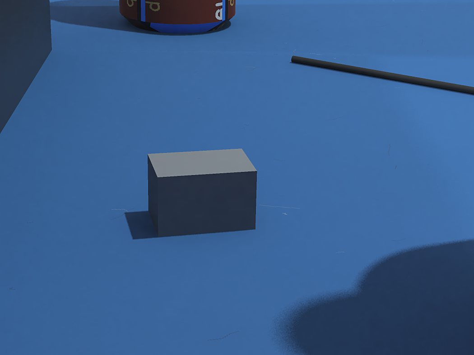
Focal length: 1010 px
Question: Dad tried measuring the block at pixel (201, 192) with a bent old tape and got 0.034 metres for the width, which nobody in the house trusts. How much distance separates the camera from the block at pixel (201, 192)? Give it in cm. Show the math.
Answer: Actual size ≈ 3.1 cm
Opposite edges: (148, 195), (256, 189)
Size in pixels = √((256 − 148)² + (195 − 189)²) = 108 px
Depth = focal length × actual size / size in pixels = 1010 × 3.1 / 108 = 29.0 cm
